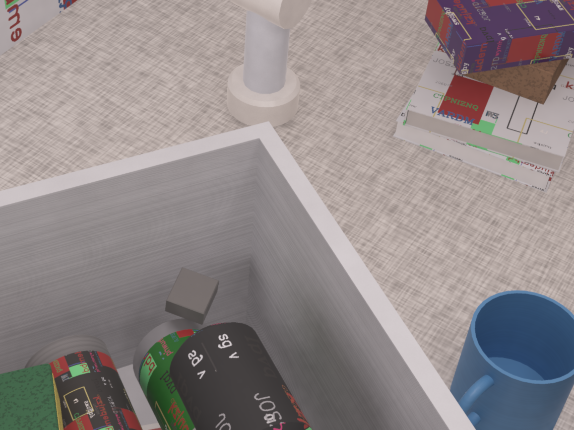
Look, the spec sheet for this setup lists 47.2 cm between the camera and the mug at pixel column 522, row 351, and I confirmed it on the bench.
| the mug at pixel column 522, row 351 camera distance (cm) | 47.2 |
